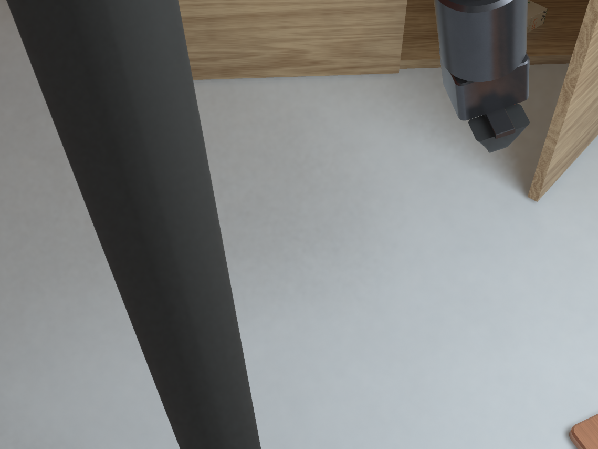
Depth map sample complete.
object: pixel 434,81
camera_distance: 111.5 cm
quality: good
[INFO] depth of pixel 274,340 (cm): 79.5
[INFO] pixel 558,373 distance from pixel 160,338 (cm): 57
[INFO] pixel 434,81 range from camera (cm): 111.5
